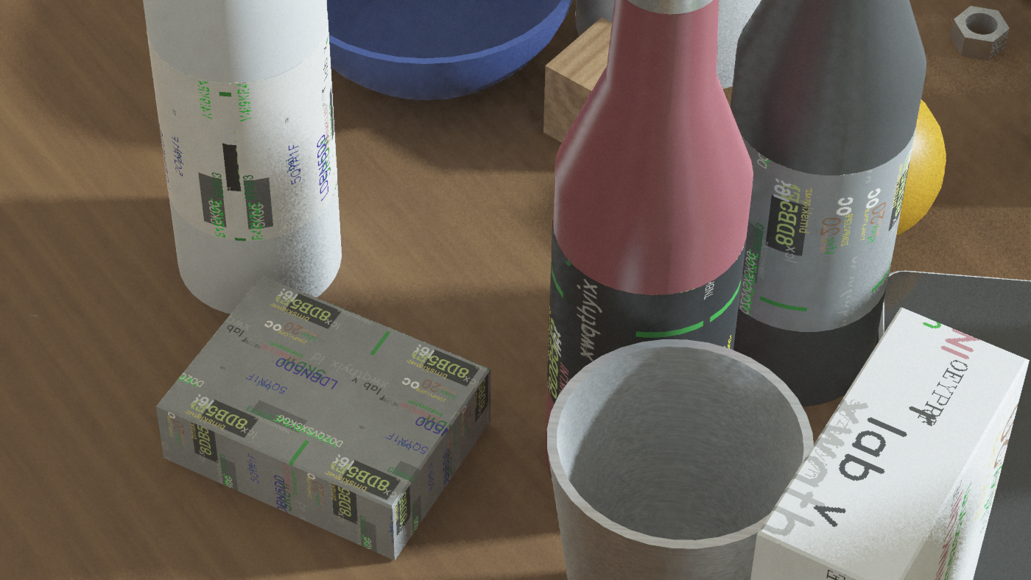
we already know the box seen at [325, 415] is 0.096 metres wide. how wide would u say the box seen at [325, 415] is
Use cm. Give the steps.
Actual span ≈ 9.6 cm (given)
There's nothing to calculate: the width is 9.6 cm.
